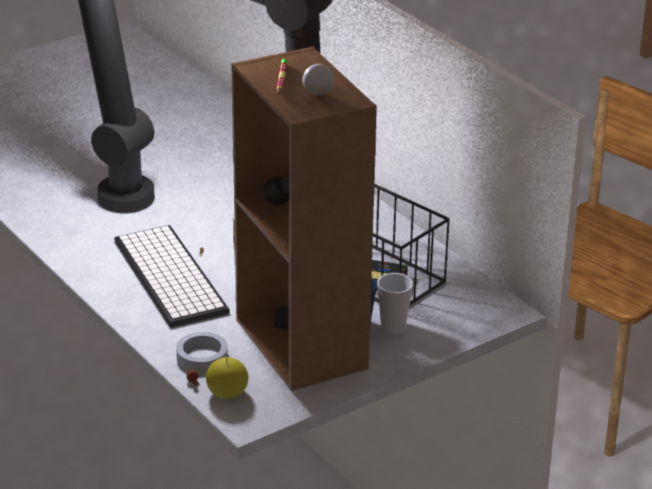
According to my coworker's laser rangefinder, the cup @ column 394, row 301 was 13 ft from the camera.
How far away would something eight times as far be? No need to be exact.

That would be 104 ft.

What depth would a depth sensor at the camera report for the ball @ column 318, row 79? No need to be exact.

The camera is 12 ft from the ball @ column 318, row 79.

